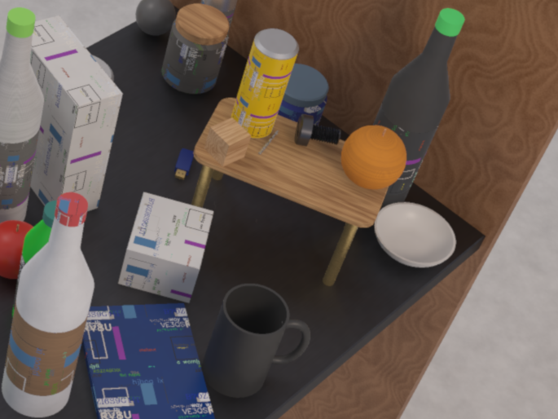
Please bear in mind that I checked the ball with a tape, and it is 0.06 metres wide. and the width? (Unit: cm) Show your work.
Actual span = 6.0 cm (from the question)
There's nothing to calculate: the width is 6.0 cm.
